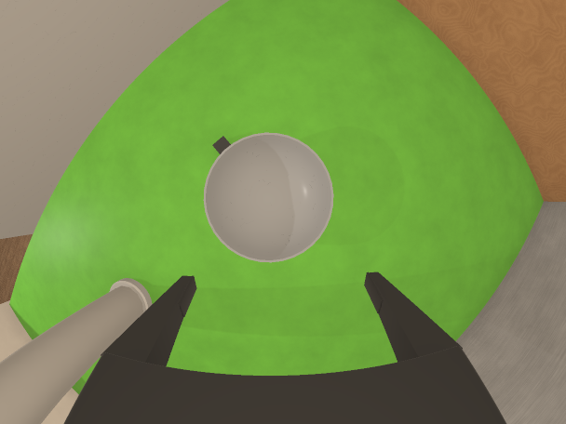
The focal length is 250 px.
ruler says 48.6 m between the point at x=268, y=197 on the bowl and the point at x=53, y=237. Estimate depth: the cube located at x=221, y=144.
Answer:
36.1 centimeters
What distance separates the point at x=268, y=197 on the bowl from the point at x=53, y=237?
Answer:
It looks closer to 48.6 centimeters, so I'd double-check that 48.6 m.
